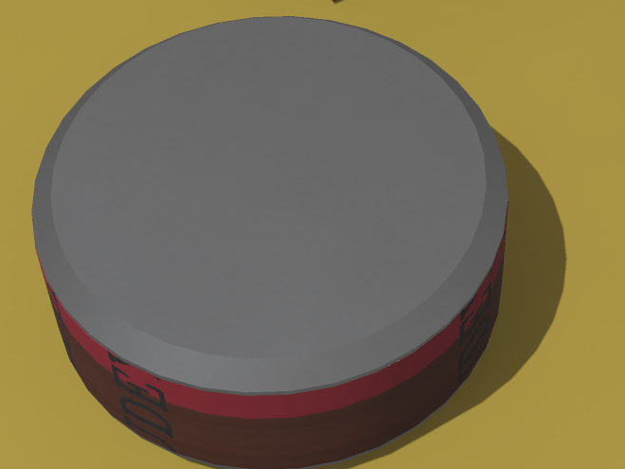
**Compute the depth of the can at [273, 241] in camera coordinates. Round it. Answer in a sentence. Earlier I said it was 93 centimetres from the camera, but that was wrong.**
The camera sees the can at [273, 241] at a depth of 30 centimetres.

